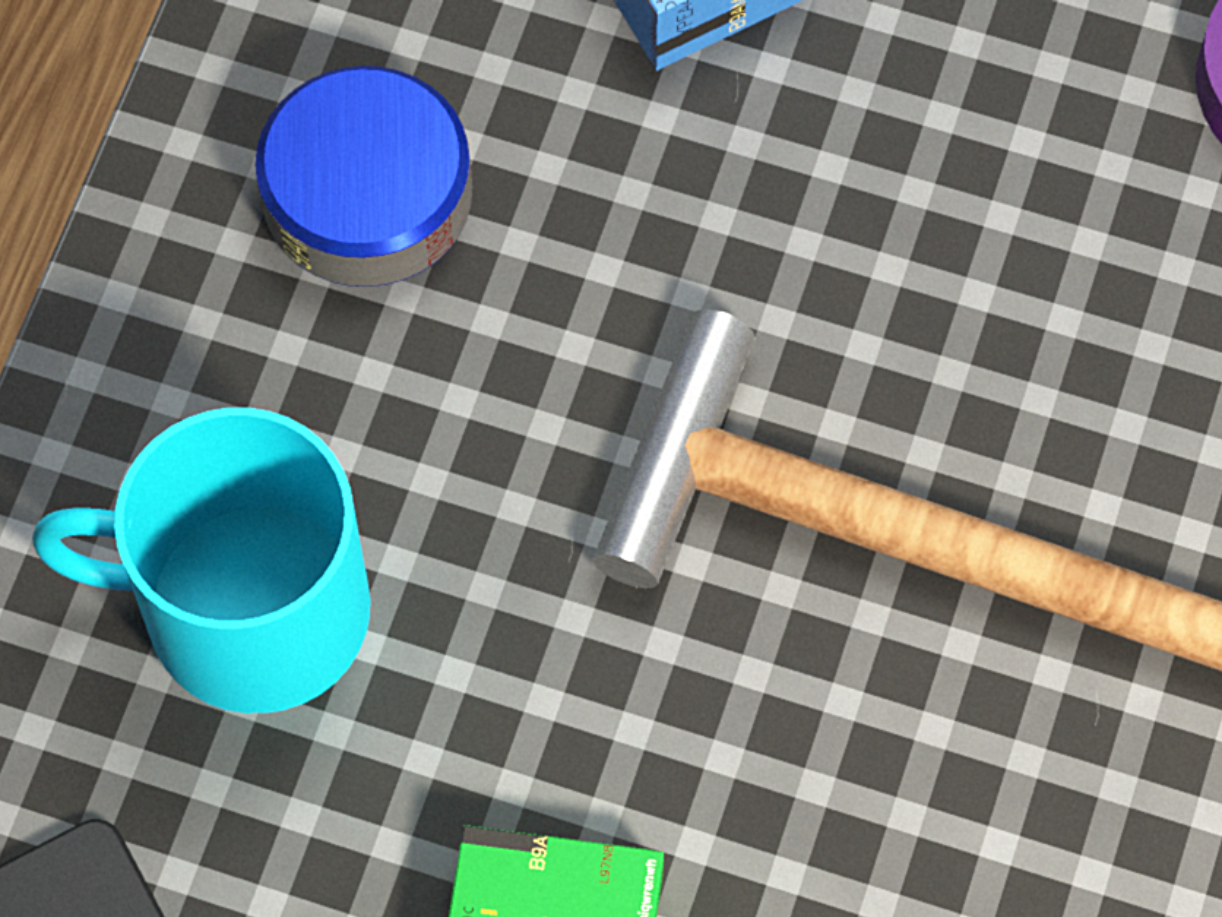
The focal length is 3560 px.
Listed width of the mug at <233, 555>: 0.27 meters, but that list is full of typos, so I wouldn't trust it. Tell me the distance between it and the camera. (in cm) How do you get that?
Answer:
Physical span ~ 11.5 cm
Edges: (137, 459), (354, 656)
Apparent span = sqrt((354 - 137)**2 + (656 - 459)**2) = 293 px
Distance = focal length * physical span / apparent span = 3560 * 11.5 / 293 = 139.7 cm
